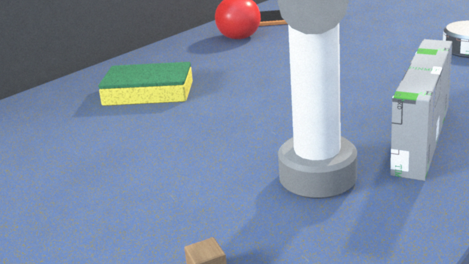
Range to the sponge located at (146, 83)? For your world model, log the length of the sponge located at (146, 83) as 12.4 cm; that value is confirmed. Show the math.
Physical size ~ 12.4 cm (from the question)
Endpoints: (98, 86), (192, 81)
Size in the image = sqrt((192 - 98)**2 + (86 - 81)**2) = 94 px
Focal length ~ 600 px
Distance from the camera = focal length * physical size / size in the image = 600 * 12.4 / 94 = 79.1 cm
